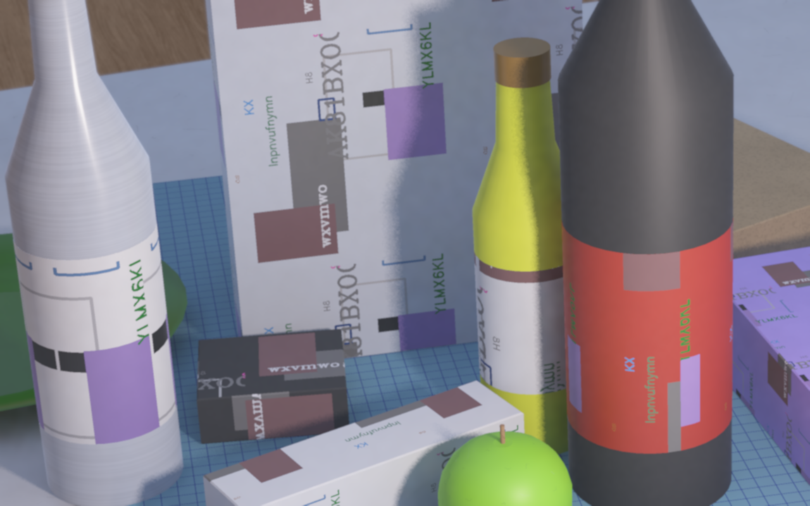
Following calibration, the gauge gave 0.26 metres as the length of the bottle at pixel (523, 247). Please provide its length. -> 0.26 metres
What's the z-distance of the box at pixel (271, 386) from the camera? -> 1.67 metres
